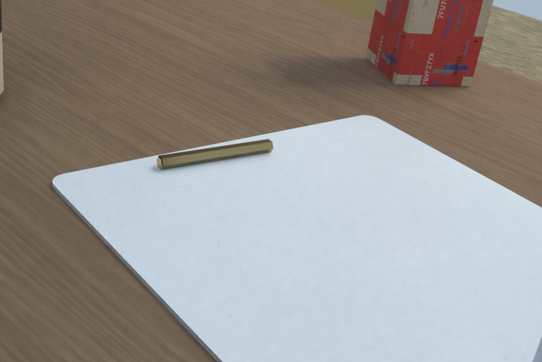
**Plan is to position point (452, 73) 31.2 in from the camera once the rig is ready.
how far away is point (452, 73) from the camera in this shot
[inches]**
approximately 26 in

